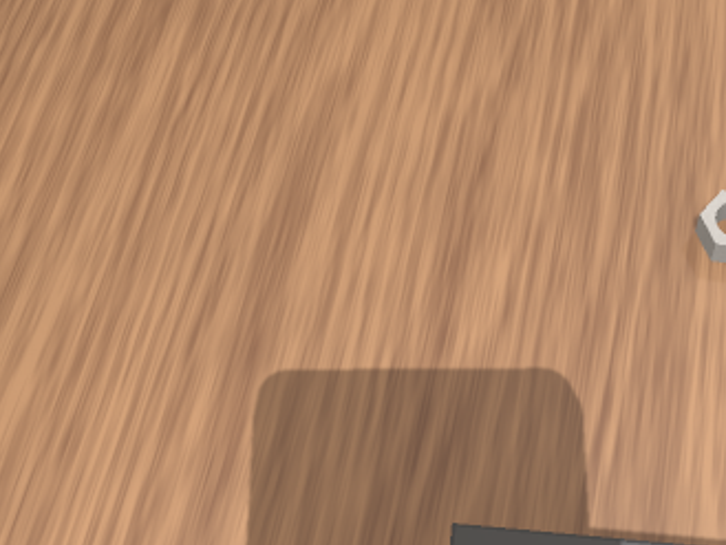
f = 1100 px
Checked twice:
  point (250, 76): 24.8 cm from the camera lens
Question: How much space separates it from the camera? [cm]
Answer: 24.8 centimetres.

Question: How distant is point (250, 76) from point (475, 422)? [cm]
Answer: 9.7 centimetres.

